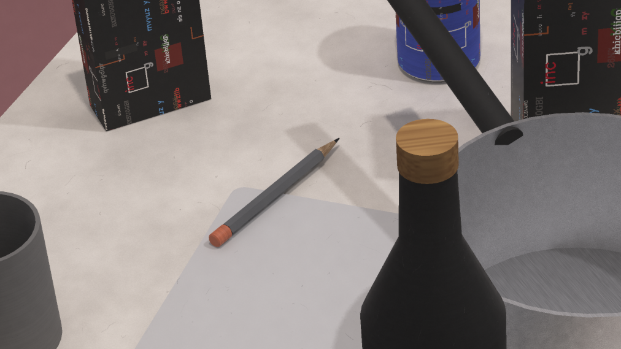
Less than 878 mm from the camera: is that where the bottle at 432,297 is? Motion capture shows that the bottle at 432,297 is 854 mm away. Yes.
